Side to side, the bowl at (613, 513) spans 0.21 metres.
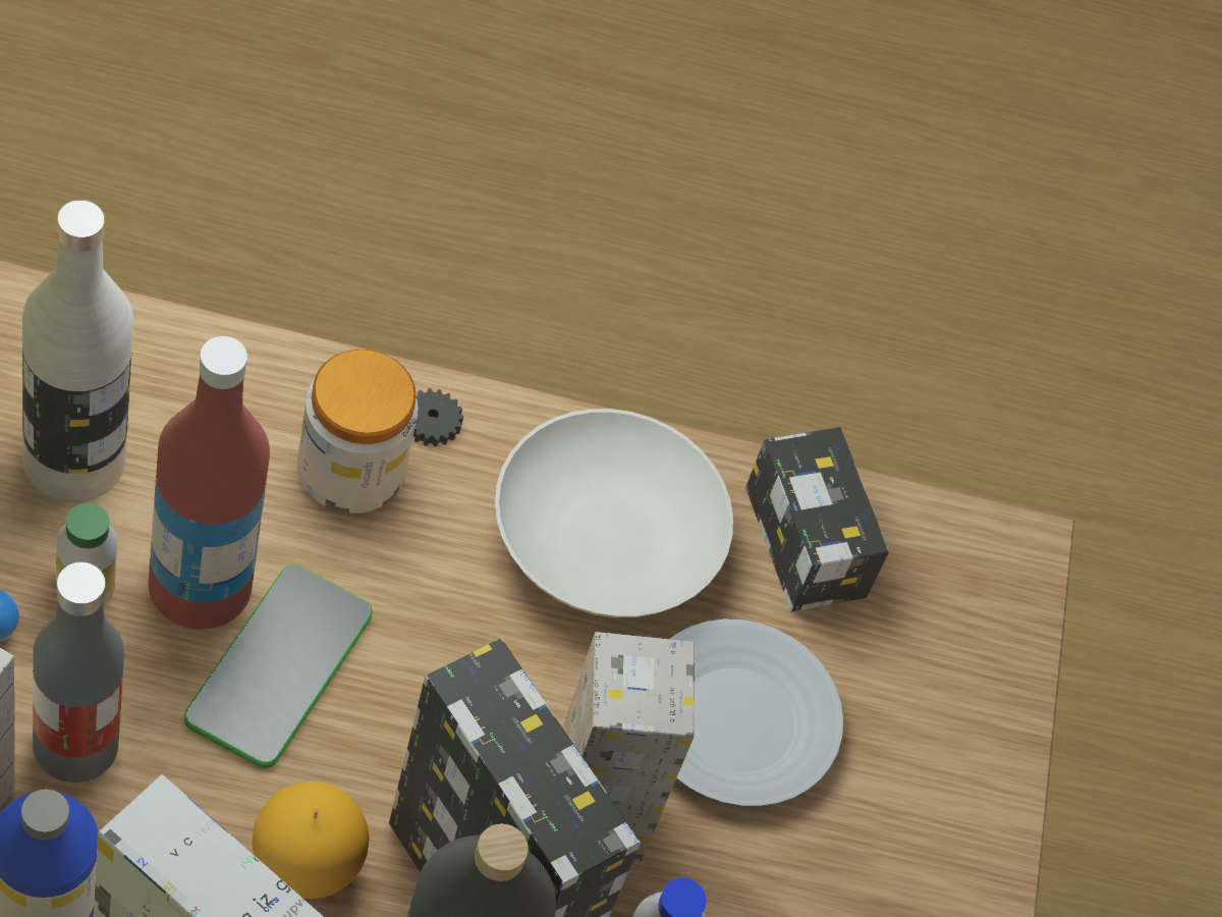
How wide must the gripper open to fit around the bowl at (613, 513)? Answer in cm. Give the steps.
True size = 21.0 cm (as stated)
So the width is 21.0 cm.
